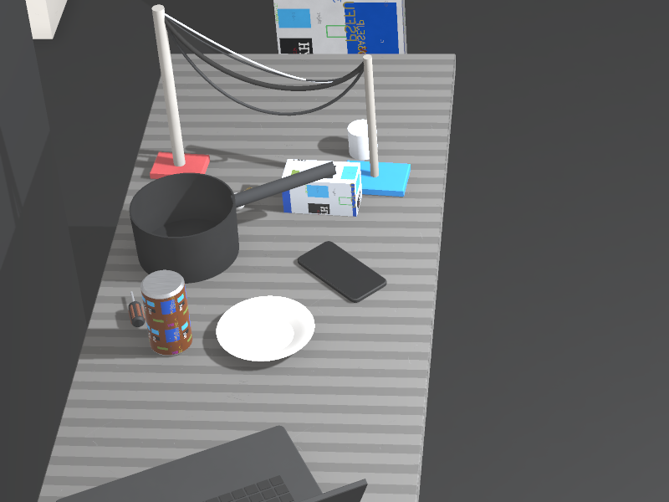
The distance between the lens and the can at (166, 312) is 2.95 metres.
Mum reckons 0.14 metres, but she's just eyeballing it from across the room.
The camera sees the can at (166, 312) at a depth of 2.95 metres.
